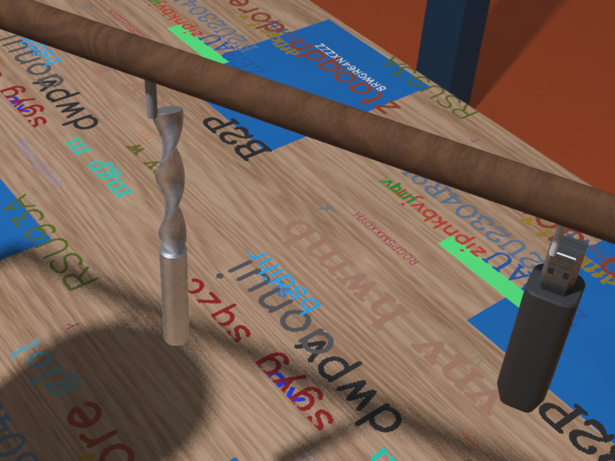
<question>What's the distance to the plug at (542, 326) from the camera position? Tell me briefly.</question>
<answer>Depth: 22.9 cm.</answer>
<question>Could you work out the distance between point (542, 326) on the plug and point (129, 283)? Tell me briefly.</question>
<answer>About 28.7 cm apart.</answer>
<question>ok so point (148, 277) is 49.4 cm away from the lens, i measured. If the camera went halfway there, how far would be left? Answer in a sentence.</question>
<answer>That would be 24.7 cm.</answer>
